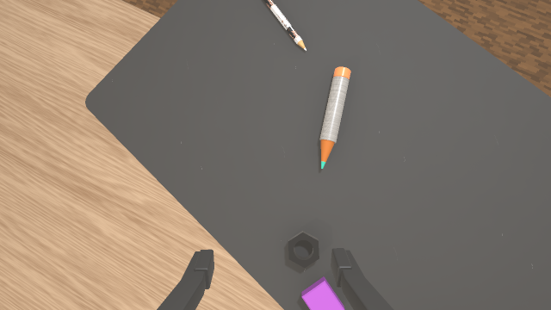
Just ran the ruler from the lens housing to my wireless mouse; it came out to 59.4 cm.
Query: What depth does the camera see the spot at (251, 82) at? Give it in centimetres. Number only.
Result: 37.5
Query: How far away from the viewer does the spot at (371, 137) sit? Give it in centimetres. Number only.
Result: 35.2
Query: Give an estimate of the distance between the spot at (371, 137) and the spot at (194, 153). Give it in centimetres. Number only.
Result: 21
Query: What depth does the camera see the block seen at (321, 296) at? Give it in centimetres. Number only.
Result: 31.6
